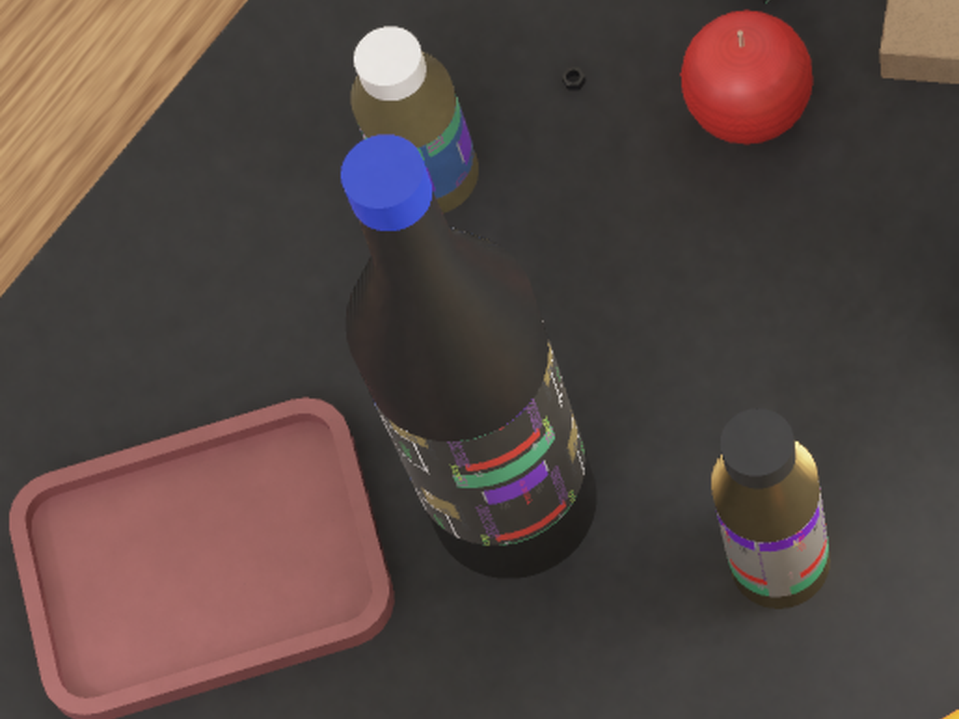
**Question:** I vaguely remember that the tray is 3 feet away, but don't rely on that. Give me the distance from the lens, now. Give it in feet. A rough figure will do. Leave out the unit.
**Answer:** 4

